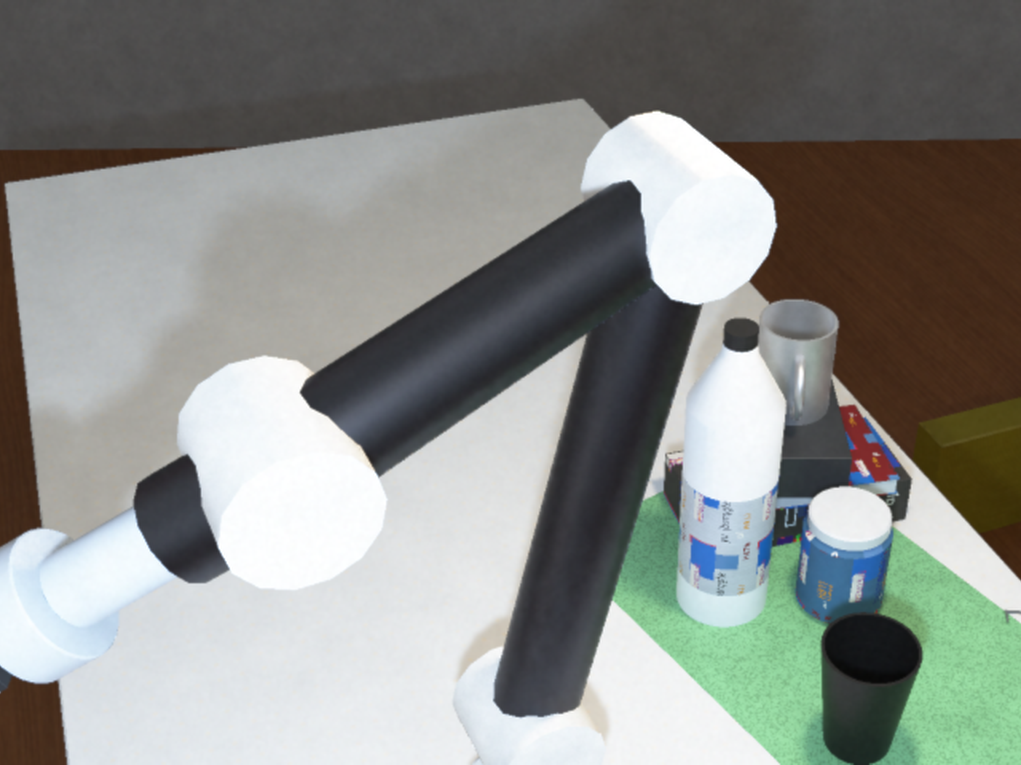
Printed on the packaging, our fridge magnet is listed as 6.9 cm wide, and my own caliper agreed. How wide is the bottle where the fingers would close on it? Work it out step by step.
Distance ≈ 124.6 cm
Edges: (682, 468), (778, 475)
Span in the image = √((778 − 682)² + (475 − 468)²) = 96 px
Focal length ≈ 1400 px
True span = distance × span in the image ÷ focal length = 124.6 × 96 ÷ 1400 = 8.5 cm
